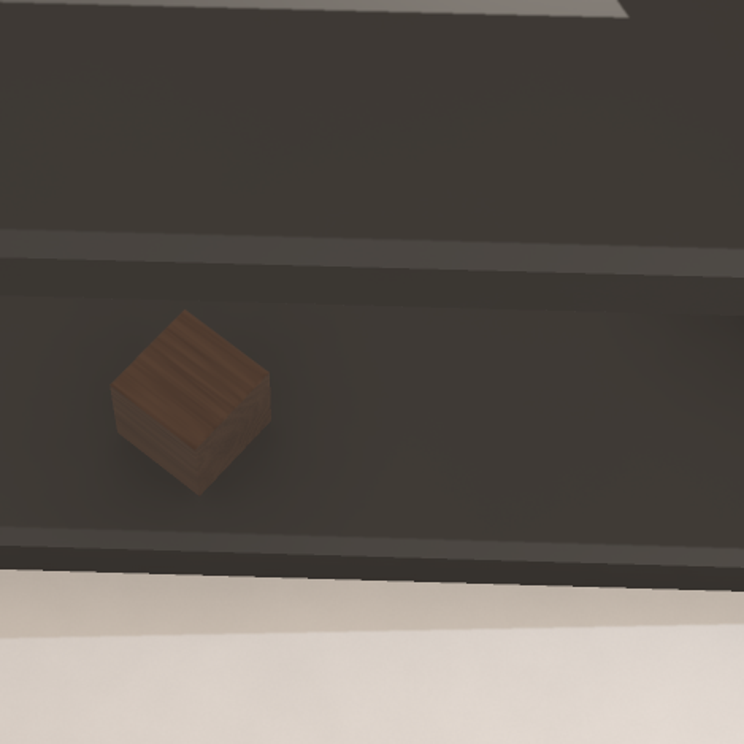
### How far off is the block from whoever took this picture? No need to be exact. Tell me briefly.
Estimated at 62 cm.

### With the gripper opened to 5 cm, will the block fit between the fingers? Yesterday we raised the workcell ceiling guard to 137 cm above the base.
yep

